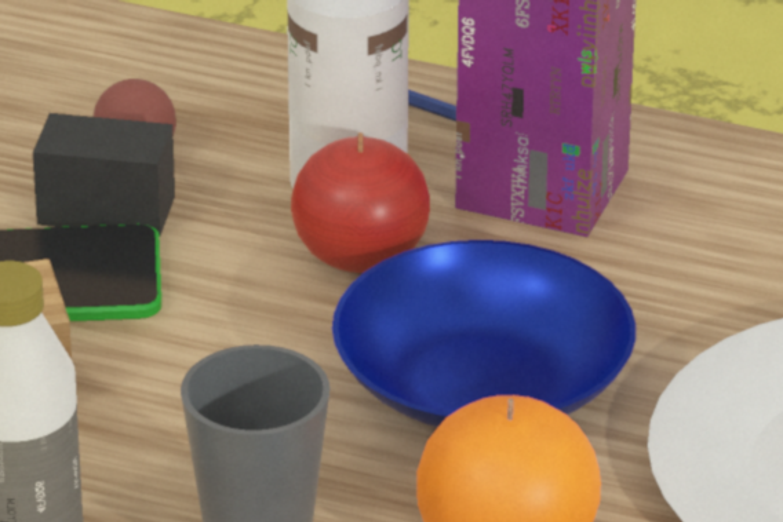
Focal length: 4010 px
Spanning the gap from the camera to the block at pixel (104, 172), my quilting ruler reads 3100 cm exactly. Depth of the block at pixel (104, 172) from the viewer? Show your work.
3100 cm can't be right, so I'll go by the picture.
Physical size ≈ 7.0 cm
Opposite edges: (33, 168), (173, 180)
Size in pixels = √((173 − 33)² + (180 − 168)²) = 141 px
Depth = focal length × physical size / size in pixels = 4010 × 7.0 / 141 = 199.1 cm
